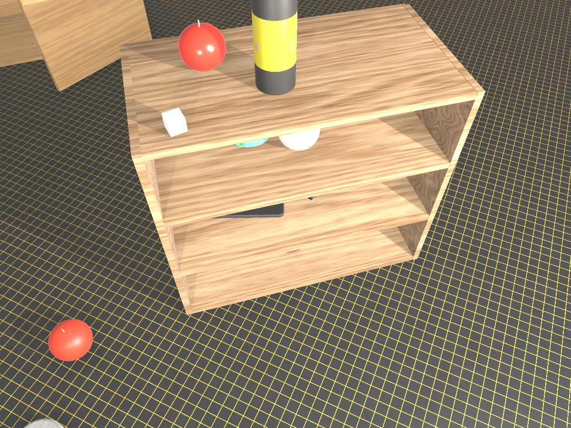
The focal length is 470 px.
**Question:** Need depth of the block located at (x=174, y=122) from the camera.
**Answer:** about 61.6cm

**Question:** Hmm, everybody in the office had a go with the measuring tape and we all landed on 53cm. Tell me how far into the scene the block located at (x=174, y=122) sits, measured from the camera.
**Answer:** 53cm

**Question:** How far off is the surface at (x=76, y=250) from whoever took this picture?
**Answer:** about 90.8cm

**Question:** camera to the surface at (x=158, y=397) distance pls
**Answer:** about 73.8cm

